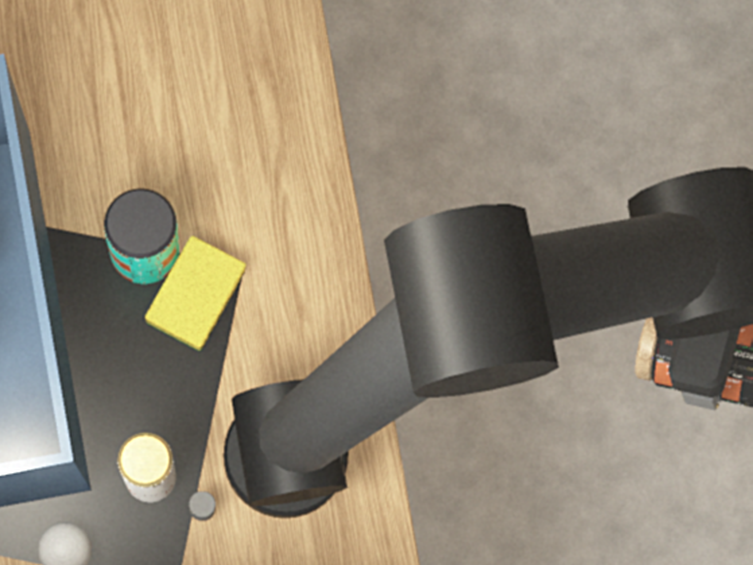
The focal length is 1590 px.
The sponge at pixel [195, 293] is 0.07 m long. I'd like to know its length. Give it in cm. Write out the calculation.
Real span = 7.0 cm (your figure)
No estimate is needed, so the answer is 7.0 cm.
